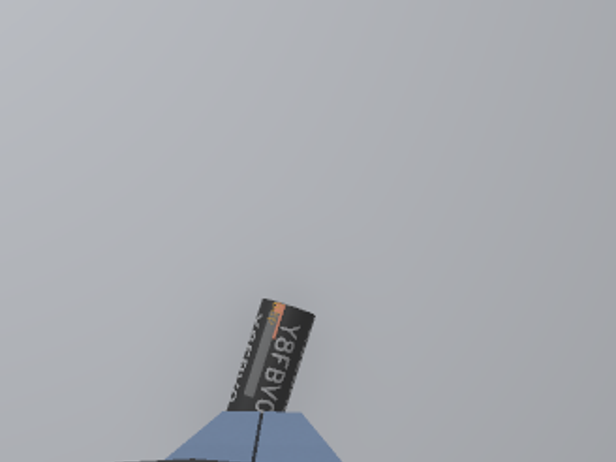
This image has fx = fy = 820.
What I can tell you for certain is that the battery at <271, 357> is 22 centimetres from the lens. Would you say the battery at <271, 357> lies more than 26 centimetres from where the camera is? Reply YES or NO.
NO
